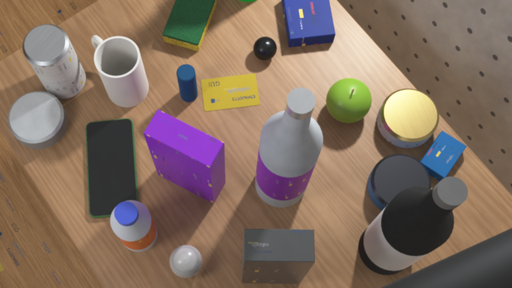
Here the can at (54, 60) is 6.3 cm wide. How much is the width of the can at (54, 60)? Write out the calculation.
Physical size ~ 6.3 cm (your figure)
Answer: 6.3 cm
